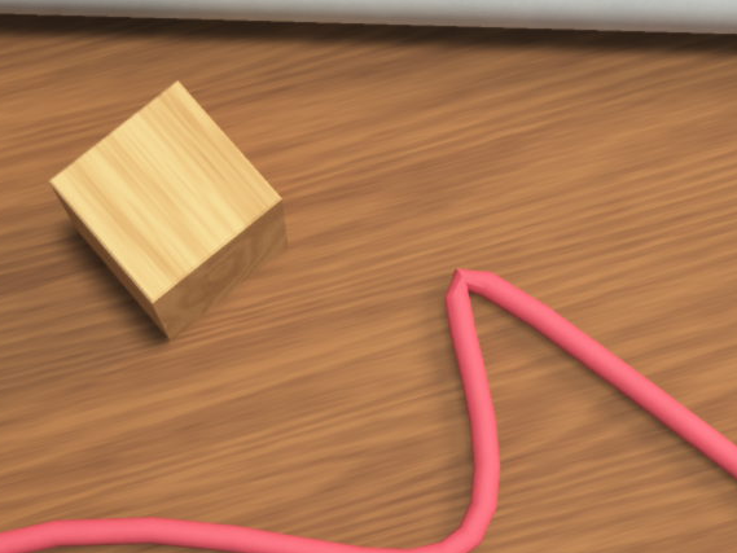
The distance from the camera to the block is 262 mm.
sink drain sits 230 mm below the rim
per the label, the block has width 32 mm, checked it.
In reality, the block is 32 mm wide.
